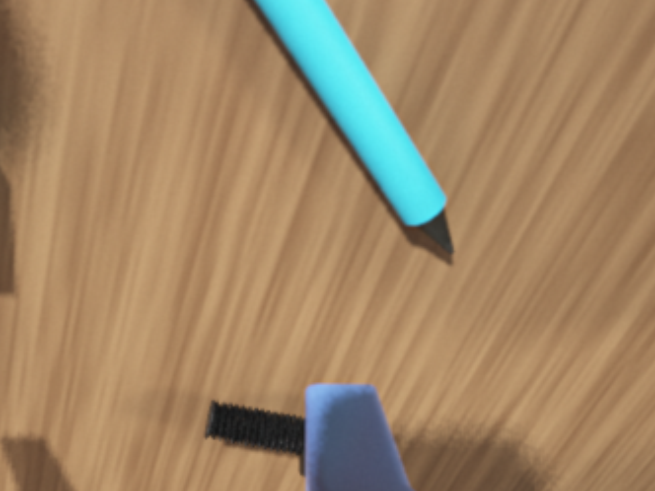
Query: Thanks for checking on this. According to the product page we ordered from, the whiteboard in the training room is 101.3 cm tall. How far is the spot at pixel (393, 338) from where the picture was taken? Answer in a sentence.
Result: I'd say 13.8 cm.
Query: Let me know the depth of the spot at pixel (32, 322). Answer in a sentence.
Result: The spot at pixel (32, 322) sits about 13.1 cm away.
